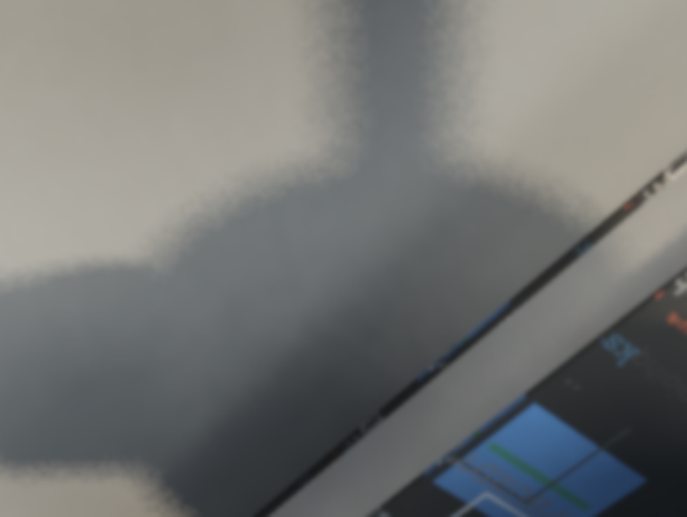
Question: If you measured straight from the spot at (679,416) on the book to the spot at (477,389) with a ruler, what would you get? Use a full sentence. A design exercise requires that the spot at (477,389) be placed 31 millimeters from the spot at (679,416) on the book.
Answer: Measured point to point, the spot at (679,416) on the book and the spot at (477,389) are 28 millimeters apart.

